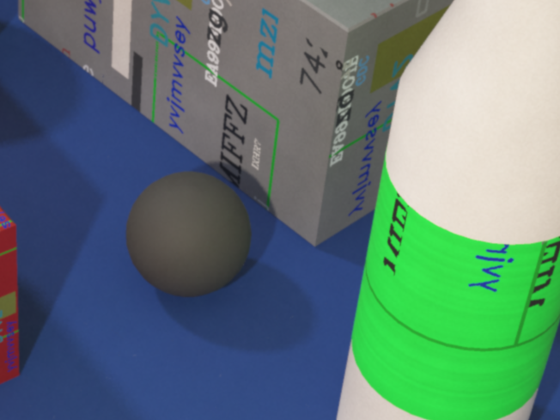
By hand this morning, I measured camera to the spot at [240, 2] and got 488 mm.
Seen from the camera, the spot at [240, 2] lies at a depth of 488 mm.
